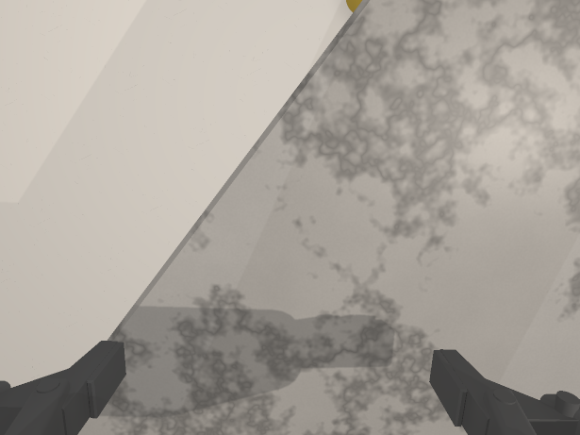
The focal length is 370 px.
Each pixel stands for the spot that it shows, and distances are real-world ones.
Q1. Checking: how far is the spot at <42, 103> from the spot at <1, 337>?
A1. 69.4 cm

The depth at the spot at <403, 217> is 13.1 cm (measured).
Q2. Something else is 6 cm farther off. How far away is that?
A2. 19.1 cm

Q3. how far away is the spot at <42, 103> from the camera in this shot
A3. 93 cm

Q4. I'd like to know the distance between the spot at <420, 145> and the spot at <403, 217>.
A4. 2.5 cm

